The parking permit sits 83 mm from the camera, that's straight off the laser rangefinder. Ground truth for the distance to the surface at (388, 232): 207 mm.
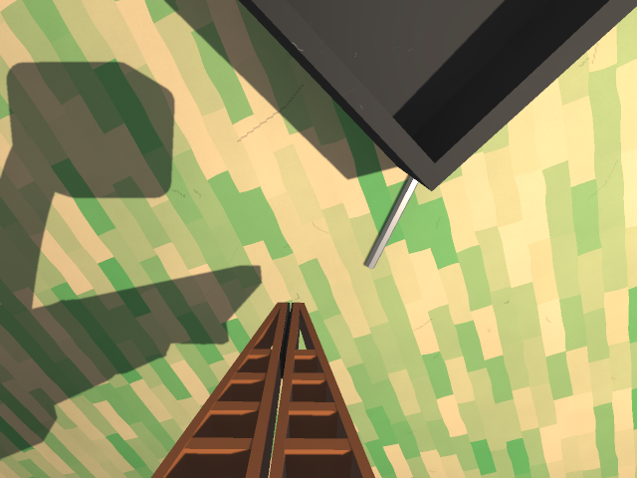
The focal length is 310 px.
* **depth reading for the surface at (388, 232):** 207 mm
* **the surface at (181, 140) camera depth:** 194 mm
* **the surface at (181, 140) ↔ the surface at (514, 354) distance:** 294 mm
